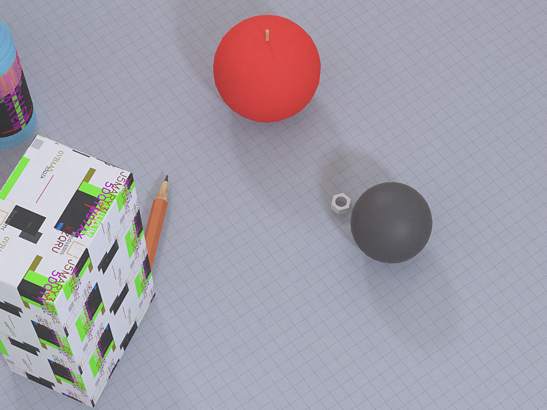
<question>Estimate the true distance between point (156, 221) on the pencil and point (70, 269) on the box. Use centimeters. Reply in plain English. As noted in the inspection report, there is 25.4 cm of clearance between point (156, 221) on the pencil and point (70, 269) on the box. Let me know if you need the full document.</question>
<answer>According to the information above, 25.4 cm.</answer>
